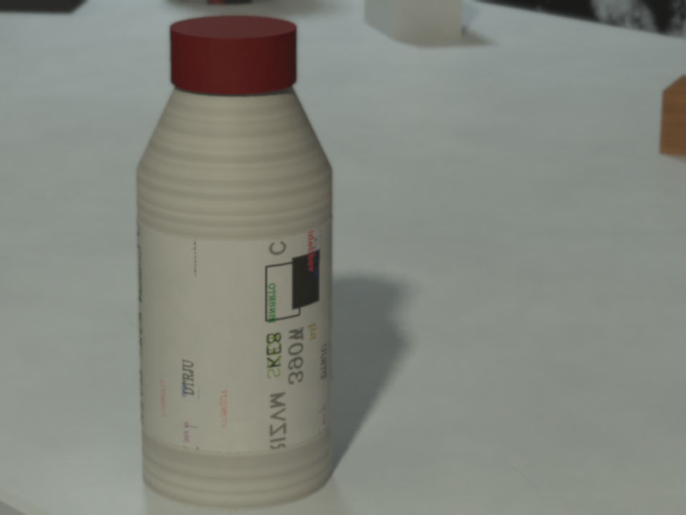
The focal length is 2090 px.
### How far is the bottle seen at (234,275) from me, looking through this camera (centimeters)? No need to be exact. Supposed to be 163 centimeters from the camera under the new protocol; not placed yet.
48 centimeters

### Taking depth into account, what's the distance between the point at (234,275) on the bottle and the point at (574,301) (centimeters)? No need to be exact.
20 centimeters

